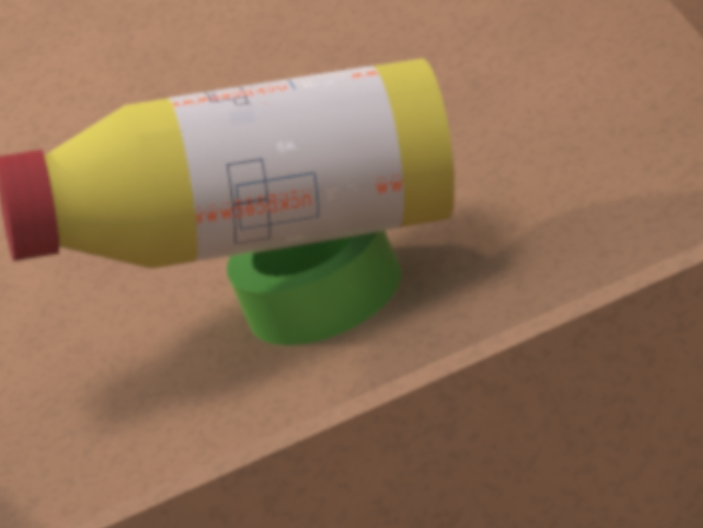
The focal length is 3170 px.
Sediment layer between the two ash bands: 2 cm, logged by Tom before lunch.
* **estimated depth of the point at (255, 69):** 108 cm
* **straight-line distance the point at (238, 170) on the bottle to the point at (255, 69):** 20.3 cm
